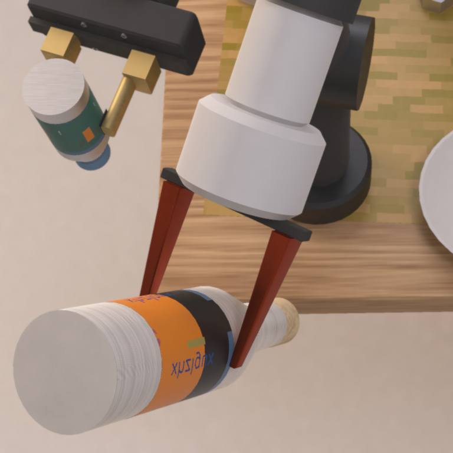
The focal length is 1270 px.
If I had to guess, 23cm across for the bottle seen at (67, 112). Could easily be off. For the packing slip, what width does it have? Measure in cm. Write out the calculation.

Distance ~ 93.5 cm
Endpoints: (44, 131), (96, 99)
Span in the image = sqrt((96 - 44)**2 + (131 - 99)**2) = 61 px
True span = distance * span in the image / focal length = 93.5 * 61 / 1270 = 4.5 cm
